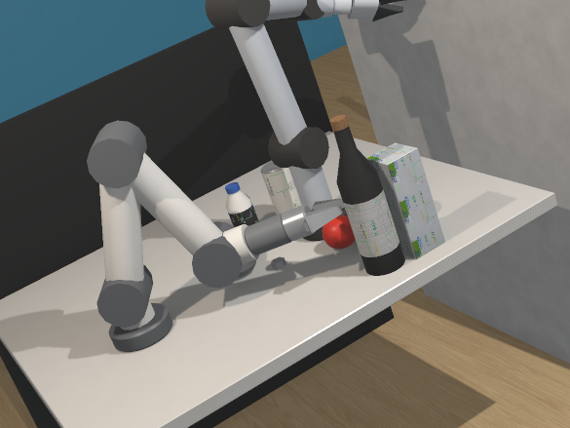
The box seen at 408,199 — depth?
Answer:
181cm
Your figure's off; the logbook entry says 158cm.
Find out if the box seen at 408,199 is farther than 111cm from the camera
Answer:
yes
